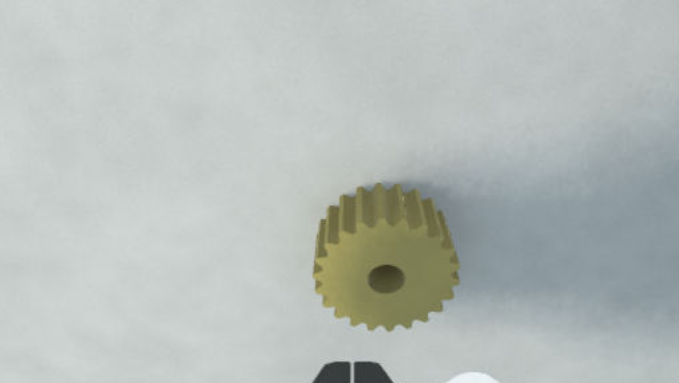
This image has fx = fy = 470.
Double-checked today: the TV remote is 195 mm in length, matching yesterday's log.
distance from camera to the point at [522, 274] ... 177 mm.
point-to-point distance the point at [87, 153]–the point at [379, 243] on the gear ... 99 mm.
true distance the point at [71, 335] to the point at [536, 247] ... 188 mm.
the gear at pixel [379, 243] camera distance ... 144 mm.
